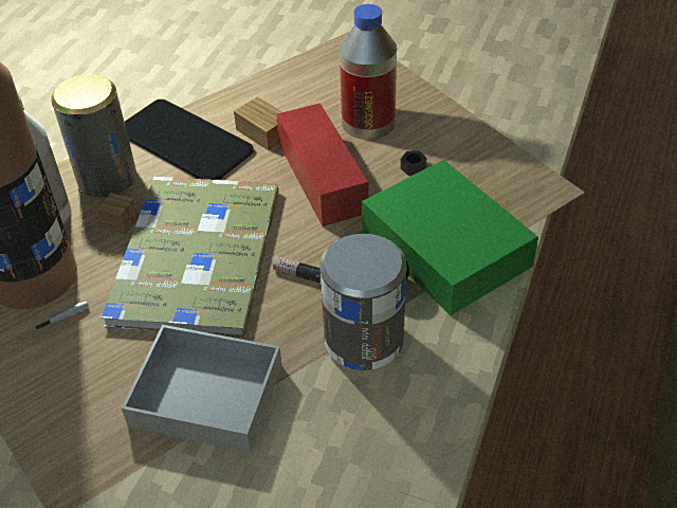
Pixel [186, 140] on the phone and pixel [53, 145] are 15.8 cm apart.
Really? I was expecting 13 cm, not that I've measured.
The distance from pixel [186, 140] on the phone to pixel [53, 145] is 15.8 cm.
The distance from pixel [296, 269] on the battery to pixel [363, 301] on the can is 16.1 cm.
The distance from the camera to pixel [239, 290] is 88.9 cm.
